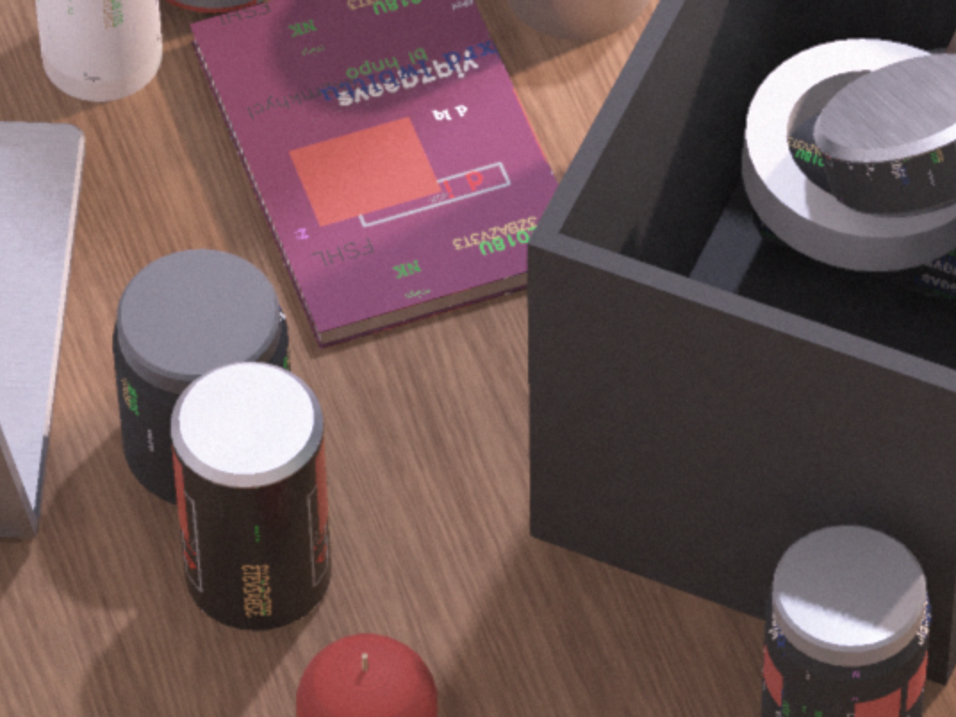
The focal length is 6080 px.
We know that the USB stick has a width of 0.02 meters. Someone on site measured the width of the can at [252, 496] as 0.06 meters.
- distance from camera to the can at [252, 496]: 2.44 meters
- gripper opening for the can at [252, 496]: 0.06 meters
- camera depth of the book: 2.65 meters
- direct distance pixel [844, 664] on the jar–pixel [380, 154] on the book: 0.39 meters
